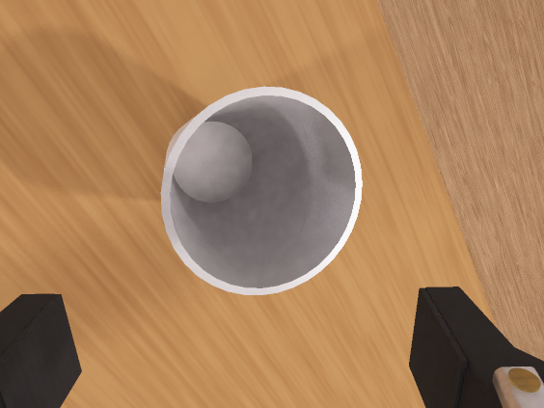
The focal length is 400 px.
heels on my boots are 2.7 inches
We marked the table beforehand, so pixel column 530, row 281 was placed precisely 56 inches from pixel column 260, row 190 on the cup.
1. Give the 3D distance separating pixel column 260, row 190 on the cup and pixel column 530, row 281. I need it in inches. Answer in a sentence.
It's 56 inches.
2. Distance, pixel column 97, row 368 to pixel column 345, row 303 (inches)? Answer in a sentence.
I get 6.4 inches.
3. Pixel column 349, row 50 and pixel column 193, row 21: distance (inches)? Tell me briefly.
Straight line: 3.7 inches.
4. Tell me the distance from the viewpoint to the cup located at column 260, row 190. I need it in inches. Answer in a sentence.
It's 8.5 inches away.
